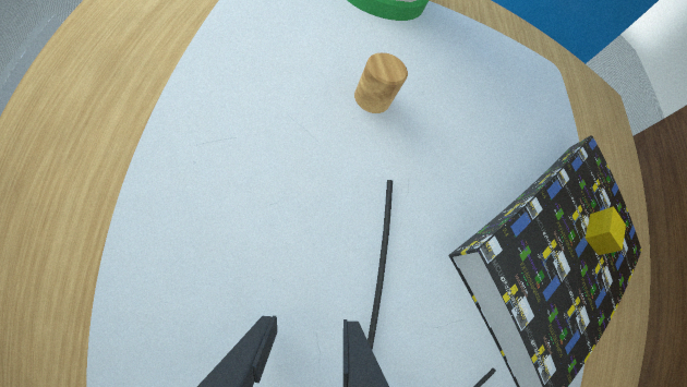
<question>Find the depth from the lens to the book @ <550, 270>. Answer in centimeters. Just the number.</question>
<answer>15.7</answer>
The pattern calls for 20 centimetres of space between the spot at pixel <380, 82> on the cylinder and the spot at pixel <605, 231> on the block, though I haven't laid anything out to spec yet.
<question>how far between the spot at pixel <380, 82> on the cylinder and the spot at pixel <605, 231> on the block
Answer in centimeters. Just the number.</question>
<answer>19.2</answer>
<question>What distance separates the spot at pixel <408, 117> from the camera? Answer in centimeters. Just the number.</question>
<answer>20.4</answer>
